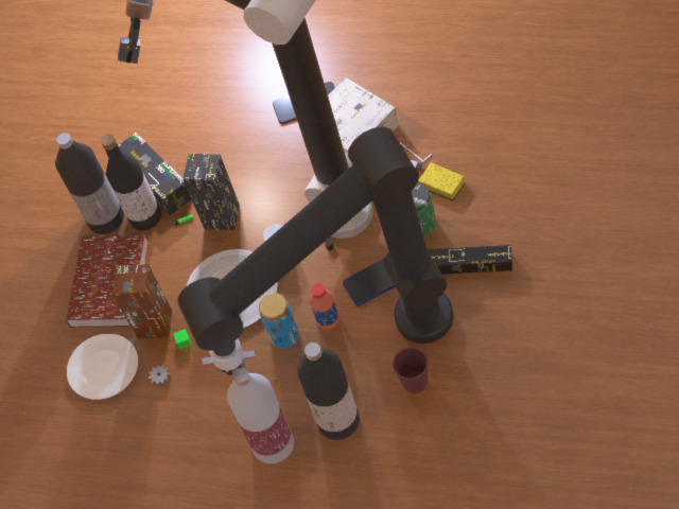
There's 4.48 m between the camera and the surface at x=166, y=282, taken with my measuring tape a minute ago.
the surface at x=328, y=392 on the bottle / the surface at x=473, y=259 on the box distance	0.69 m
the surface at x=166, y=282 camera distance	4.48 m
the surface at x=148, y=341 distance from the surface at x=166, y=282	0.21 m
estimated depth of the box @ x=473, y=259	4.29 m
